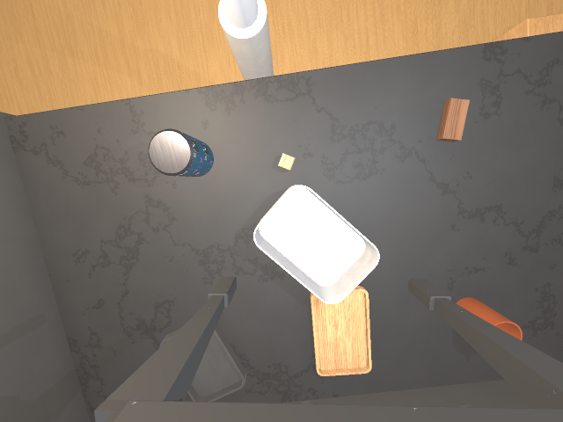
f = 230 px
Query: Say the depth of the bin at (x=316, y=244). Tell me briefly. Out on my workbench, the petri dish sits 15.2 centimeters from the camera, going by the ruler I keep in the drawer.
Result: 48.9 centimeters, roughly.
